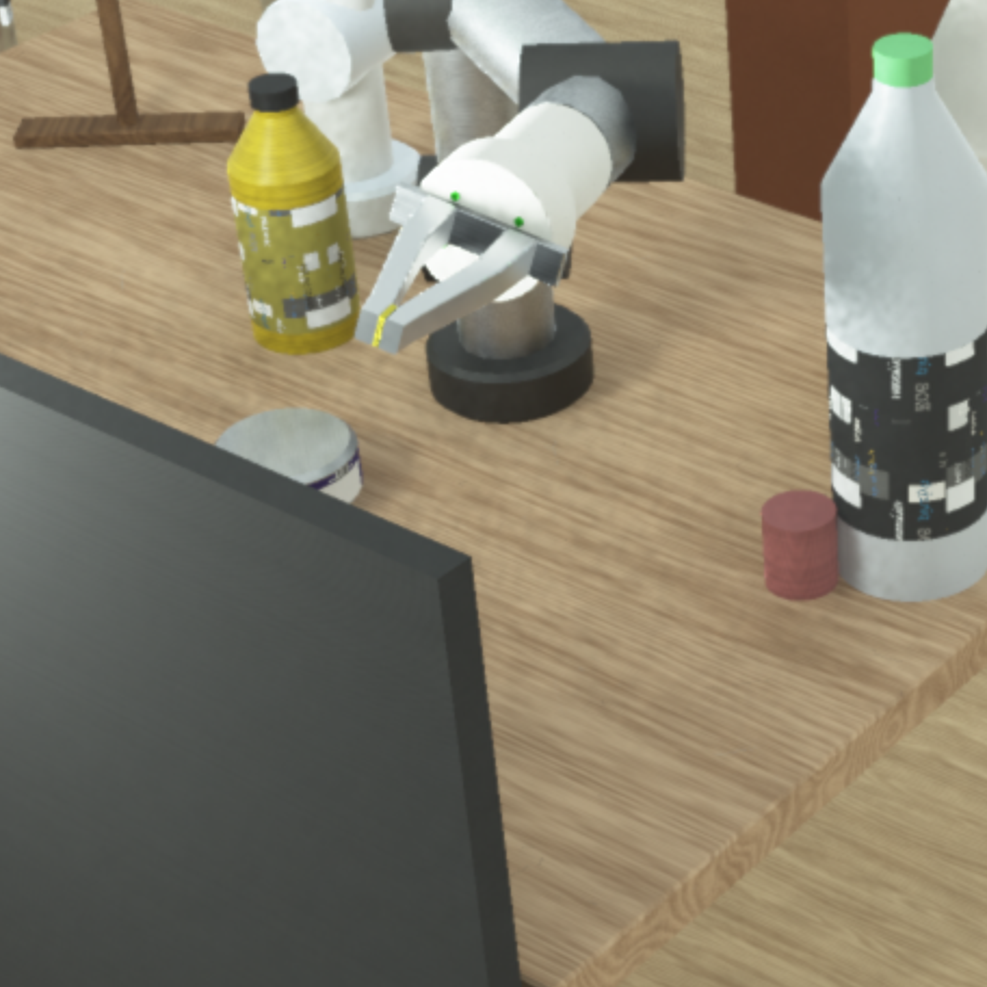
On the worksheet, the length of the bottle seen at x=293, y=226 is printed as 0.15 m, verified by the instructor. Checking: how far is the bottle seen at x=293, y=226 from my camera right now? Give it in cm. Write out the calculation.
True size ≈ 15.0 cm (your figure)
Edge pixels: (270, 75), (312, 351)
Size in the image = √((312 − 270)² + (351 − 75)²) = 279 px
Focal length ≈ 2940 px
Distance from the camera = focal length × true size / size in the image = 2940 × 15.0 / 279 = 158.1 cm
